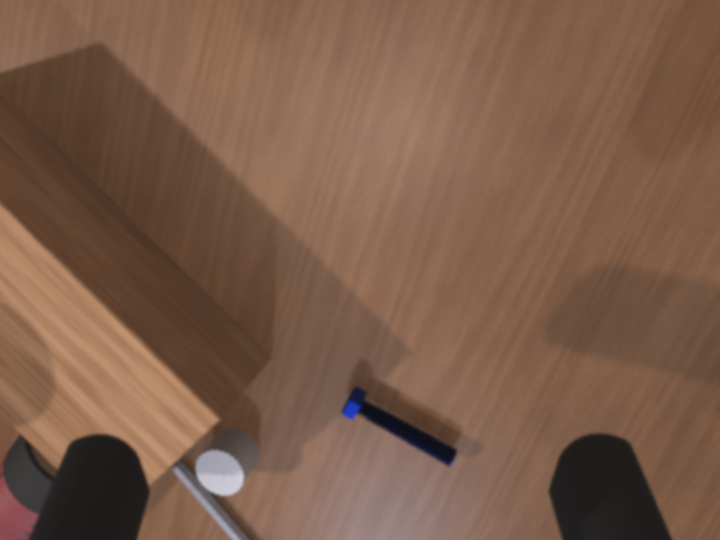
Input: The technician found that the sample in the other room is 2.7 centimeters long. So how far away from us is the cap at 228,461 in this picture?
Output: 19.7 centimeters
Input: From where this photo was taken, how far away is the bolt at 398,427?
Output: 19 centimeters
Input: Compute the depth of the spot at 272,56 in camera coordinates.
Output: 17.2 centimeters
